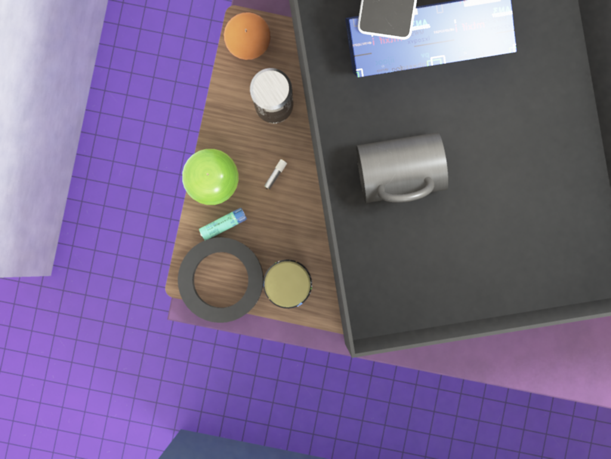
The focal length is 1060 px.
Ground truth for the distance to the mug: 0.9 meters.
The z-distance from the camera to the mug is 0.9 meters.
